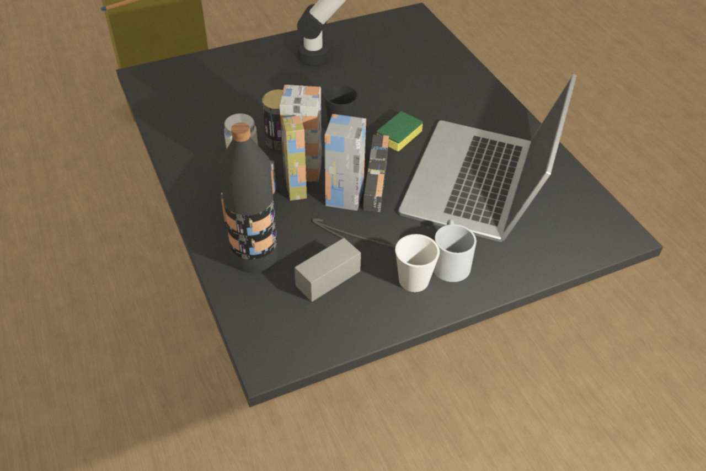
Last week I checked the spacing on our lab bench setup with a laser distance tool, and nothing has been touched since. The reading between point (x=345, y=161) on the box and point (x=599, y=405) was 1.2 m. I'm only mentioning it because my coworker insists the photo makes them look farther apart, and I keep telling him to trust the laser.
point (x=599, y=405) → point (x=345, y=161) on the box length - 1.2 m.
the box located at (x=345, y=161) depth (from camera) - 1.47 m.
